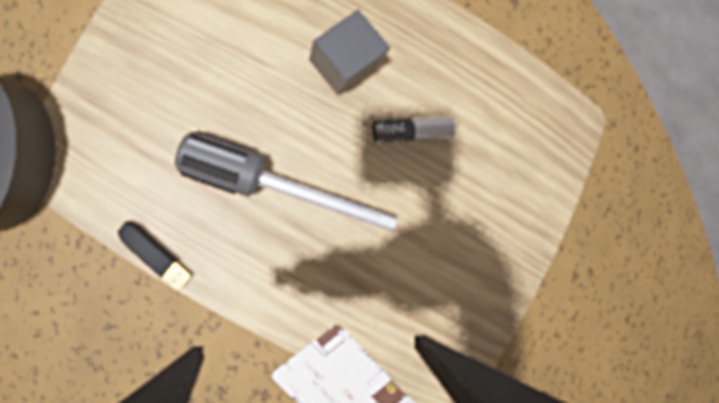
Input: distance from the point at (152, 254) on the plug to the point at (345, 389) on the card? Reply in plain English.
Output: About 148 mm, straight-line.
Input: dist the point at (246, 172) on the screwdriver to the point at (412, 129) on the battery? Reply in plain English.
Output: Approximately 99 mm.
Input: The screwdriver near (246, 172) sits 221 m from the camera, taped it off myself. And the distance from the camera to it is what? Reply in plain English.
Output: That 221 m doesn't fit this picture. I'd estimate 221 mm.
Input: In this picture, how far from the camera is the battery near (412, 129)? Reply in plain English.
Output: Looks like 250 mm.
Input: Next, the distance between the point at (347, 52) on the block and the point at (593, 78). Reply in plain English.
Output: My estimate is 203 mm.
